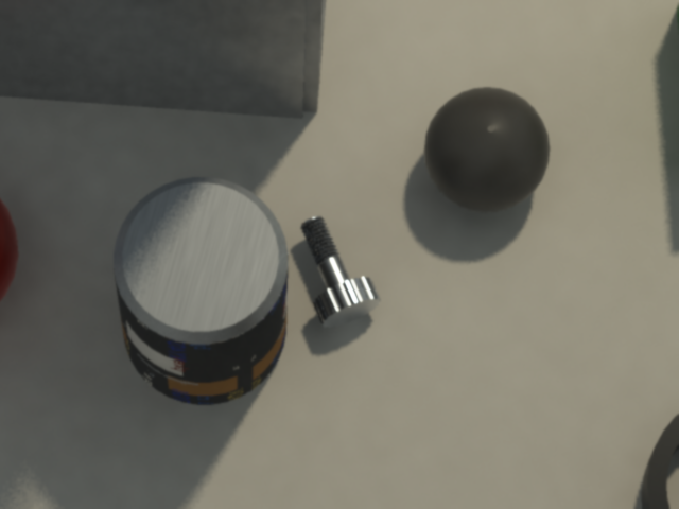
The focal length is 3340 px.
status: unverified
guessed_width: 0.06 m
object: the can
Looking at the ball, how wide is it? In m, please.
0.05
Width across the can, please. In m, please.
0.07
